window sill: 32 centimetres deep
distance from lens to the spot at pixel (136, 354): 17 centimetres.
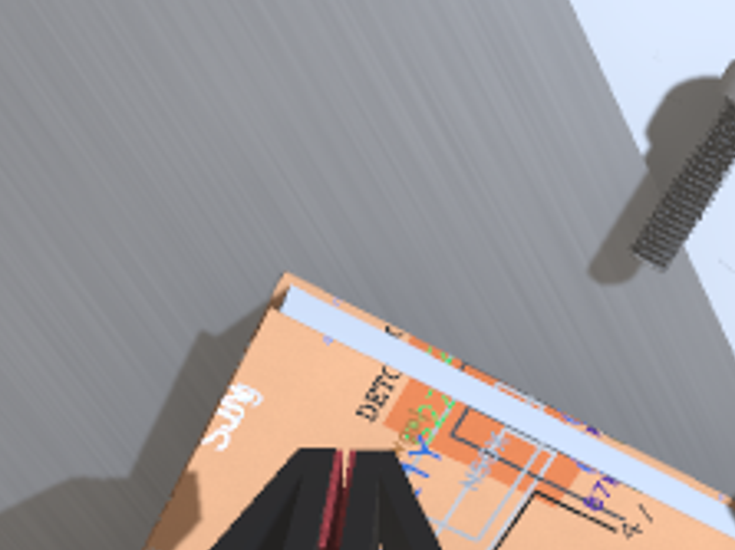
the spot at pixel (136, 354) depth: 17 centimetres
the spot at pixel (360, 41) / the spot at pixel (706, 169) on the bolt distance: 5 centimetres
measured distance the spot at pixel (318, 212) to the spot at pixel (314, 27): 3 centimetres
